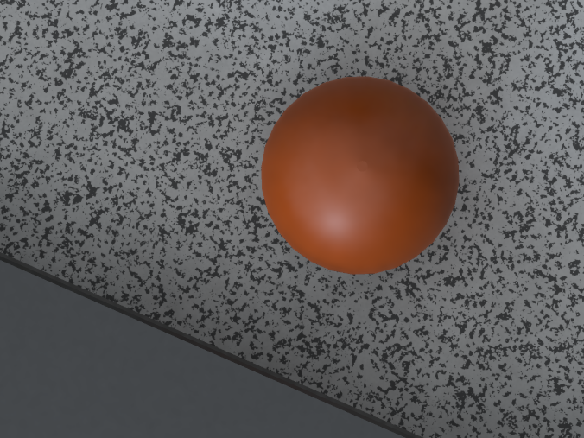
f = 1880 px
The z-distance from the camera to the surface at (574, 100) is 46 cm.
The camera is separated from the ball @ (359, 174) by 41 cm.
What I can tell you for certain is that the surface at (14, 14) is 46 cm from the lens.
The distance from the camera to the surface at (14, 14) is 46 cm.
